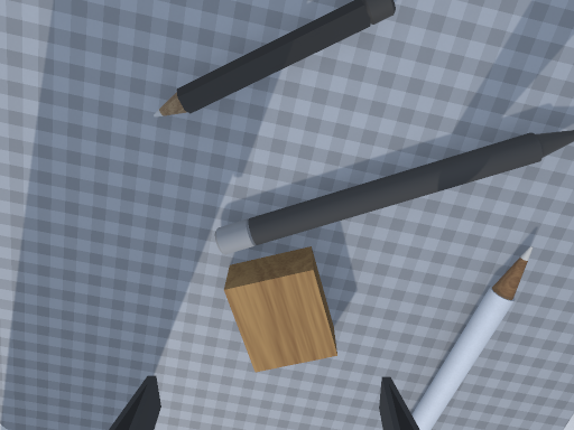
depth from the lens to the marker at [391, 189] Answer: about 173 millimetres
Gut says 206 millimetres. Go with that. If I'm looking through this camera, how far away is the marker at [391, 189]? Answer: about 173 millimetres
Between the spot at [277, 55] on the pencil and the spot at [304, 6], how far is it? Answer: about 19 millimetres
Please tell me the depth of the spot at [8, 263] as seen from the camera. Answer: about 200 millimetres
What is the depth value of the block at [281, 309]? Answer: about 185 millimetres
